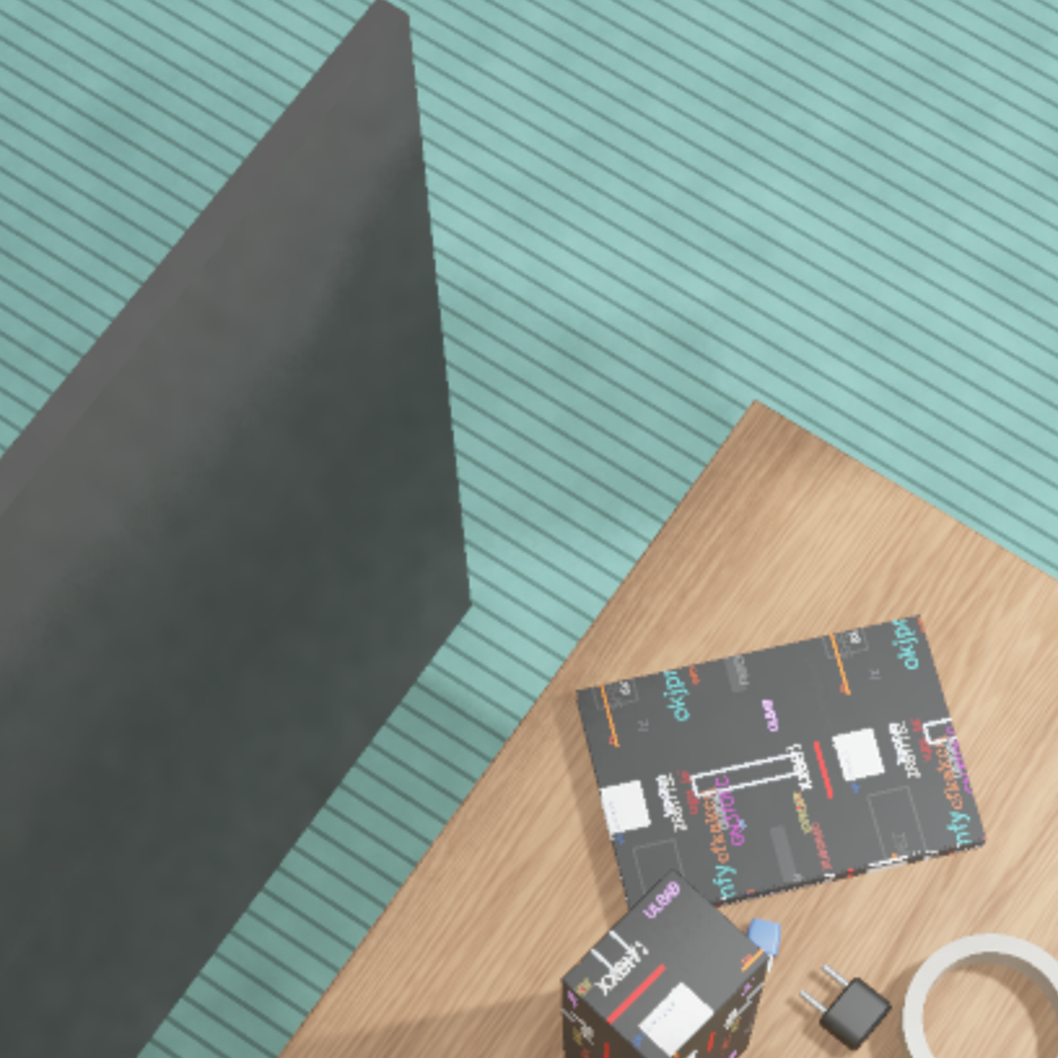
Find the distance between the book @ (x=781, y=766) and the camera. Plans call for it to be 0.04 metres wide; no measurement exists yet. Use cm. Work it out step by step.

Physical size ~ 13.5 cm
Opposite edges: (754, 652), (807, 885)
Apparent size = sqrt((807 - 754)**2 + (885 - 652)**2) = 239 px
Focal length ~ 2710 px
Distance = focal length * physical size / apparent size = 2710 * 13.5 / 239 = 153.1 cm
